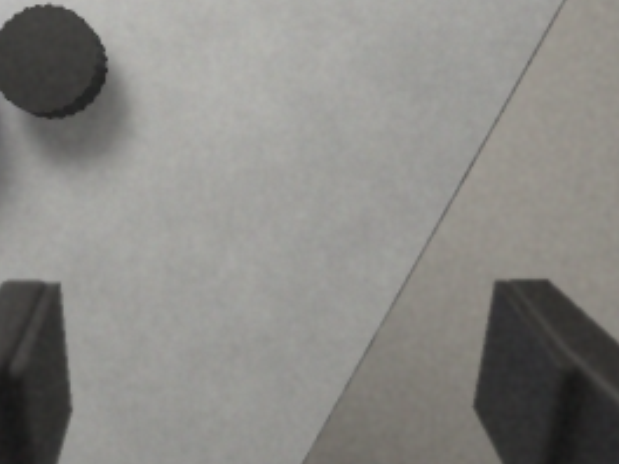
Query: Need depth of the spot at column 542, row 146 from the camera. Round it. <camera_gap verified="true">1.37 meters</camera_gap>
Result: 1.37 meters
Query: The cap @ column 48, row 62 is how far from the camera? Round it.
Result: about 0.44 meters
